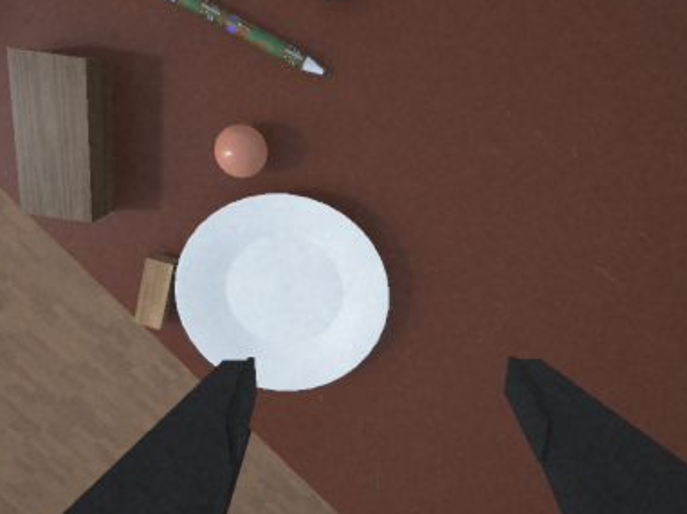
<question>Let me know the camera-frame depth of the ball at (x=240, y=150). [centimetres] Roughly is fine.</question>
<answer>40 centimetres</answer>
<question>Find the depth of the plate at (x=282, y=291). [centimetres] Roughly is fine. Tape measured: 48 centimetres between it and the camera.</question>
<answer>48 centimetres</answer>
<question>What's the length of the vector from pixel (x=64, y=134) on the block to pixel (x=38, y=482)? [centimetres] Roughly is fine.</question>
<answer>167 centimetres</answer>
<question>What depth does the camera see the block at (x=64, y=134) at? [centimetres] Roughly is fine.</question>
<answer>40 centimetres</answer>
